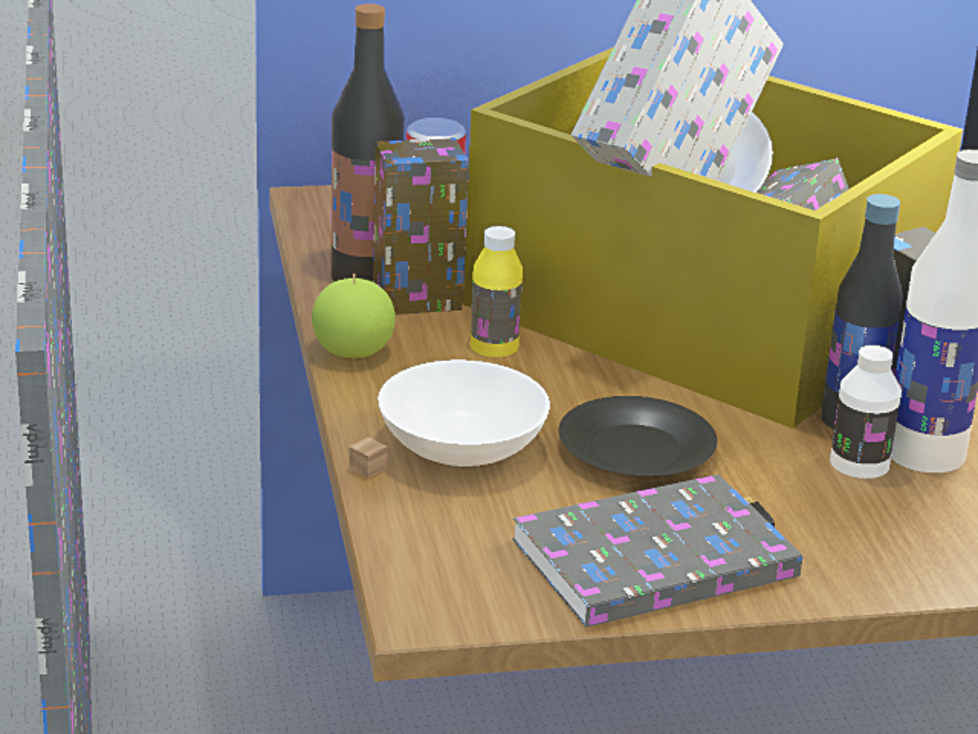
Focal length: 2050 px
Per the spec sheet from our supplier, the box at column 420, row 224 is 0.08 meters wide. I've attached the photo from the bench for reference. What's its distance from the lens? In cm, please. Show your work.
Physical size ~ 8.0 cm (given)
Edge pixels: (375, 225), (465, 227)
Size in pixels = sqrt((465 - 375)**2 + (227 - 225)**2) = 90 px
Depth = focal length * physical size / size in pixels = 2050 * 8.0 / 90 = 182.2 cm
